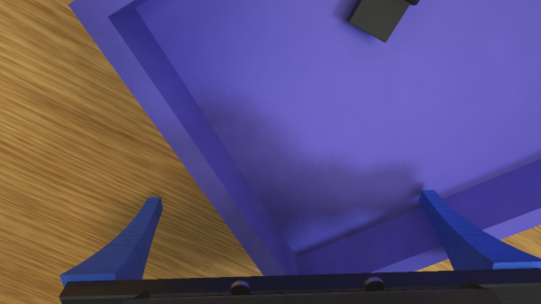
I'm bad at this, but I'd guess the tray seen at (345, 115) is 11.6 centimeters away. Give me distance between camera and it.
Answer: 13.9 centimeters
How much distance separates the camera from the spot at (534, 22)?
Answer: 12.5 centimeters
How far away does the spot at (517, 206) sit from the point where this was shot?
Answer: 13.4 centimeters
